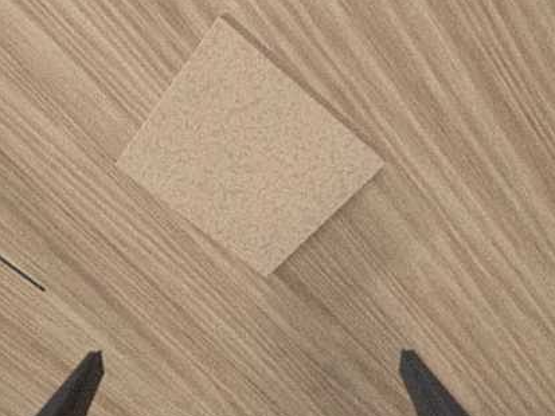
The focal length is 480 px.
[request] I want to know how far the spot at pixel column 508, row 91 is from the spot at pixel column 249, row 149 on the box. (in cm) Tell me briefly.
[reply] Roughly 18.2 cm in a straight line.
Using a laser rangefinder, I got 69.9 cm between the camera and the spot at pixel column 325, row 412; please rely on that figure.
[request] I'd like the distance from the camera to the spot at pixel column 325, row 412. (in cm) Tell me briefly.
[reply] The camera is 69.9 cm from the spot at pixel column 325, row 412.
